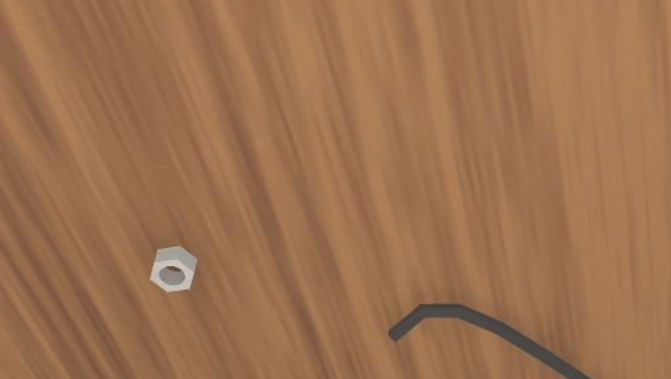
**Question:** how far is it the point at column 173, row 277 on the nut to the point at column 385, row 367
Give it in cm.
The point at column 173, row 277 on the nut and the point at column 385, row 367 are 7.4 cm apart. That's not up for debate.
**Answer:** 7.4 cm

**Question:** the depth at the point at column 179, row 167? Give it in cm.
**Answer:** About 25 cm

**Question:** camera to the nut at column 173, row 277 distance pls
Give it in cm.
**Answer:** About 27 cm

